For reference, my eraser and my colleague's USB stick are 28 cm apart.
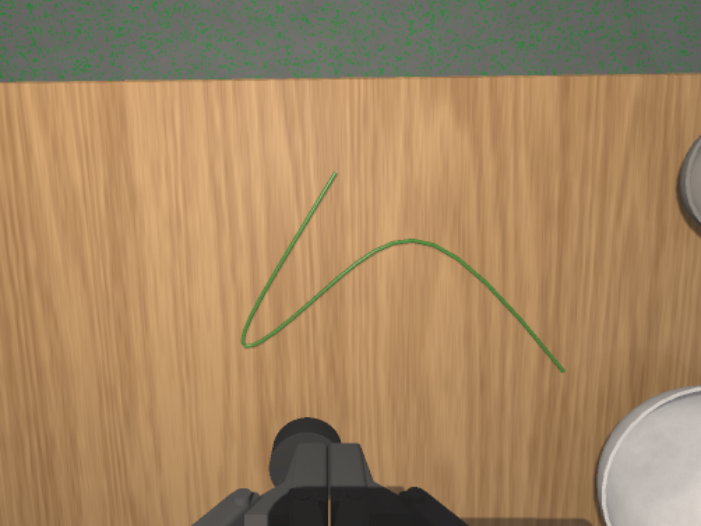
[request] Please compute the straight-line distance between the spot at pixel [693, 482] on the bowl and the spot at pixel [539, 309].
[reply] about 21.1 cm
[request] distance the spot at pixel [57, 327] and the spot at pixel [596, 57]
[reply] about 112.5 cm
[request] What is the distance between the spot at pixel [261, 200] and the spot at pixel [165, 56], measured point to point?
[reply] about 76.5 cm
